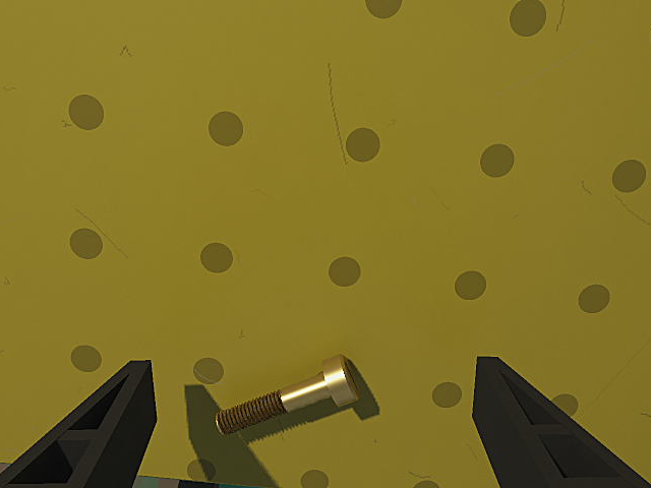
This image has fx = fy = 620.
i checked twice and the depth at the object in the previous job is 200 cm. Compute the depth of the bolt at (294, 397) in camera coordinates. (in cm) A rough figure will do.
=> Approx. 14 cm
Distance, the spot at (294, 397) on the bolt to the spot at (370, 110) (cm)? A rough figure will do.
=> Approx. 7 cm
